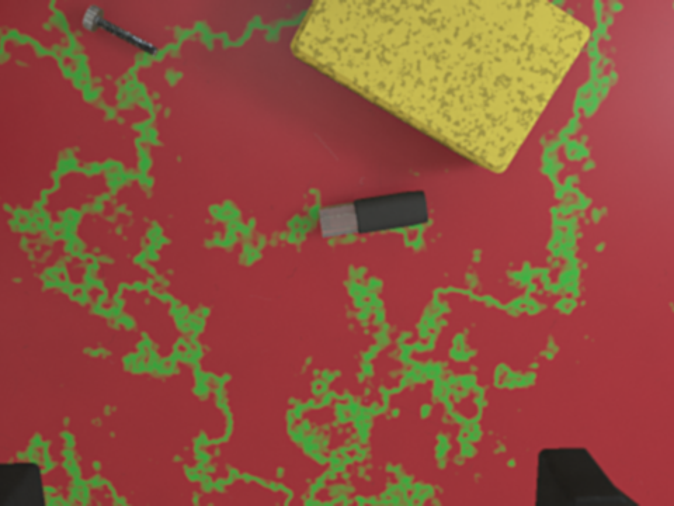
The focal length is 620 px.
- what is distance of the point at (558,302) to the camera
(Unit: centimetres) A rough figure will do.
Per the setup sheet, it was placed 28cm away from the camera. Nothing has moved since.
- 28cm
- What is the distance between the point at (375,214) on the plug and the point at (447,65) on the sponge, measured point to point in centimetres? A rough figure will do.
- 6cm
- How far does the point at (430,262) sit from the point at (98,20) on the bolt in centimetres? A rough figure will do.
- 17cm
